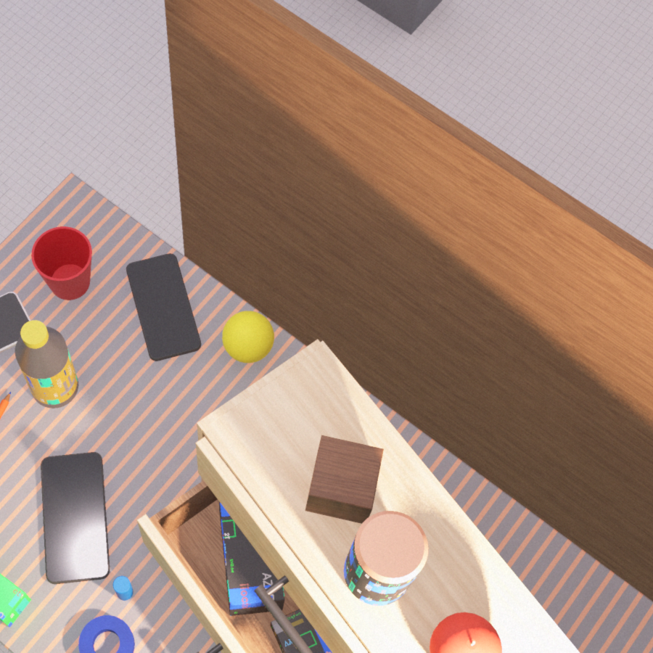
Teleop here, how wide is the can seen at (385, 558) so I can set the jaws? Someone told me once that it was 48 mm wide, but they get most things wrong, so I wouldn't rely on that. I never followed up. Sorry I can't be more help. 63 mm
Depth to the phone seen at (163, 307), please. 1583 mm
